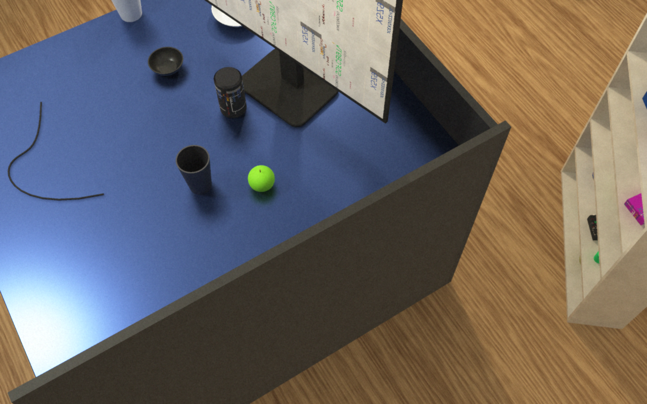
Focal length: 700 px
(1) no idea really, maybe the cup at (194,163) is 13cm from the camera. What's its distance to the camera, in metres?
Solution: 1.59 metres
